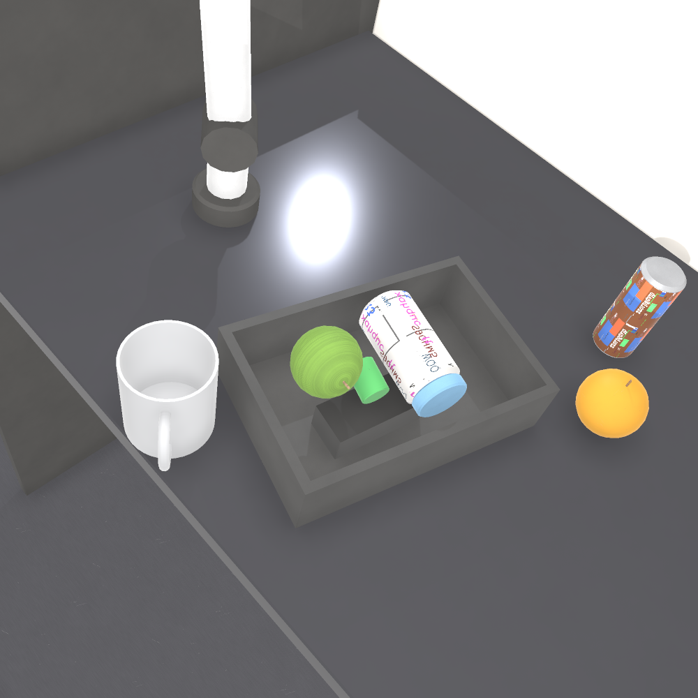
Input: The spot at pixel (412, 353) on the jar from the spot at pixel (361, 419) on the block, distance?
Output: 8.6 centimeters
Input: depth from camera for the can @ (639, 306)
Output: 86.1 centimeters
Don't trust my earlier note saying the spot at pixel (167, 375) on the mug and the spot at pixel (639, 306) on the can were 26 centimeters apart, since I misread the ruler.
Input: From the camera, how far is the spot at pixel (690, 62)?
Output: 94.4 centimeters
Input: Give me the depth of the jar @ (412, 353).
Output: 76.1 centimeters
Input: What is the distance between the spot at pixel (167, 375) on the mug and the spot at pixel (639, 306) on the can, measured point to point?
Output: 52.8 centimeters
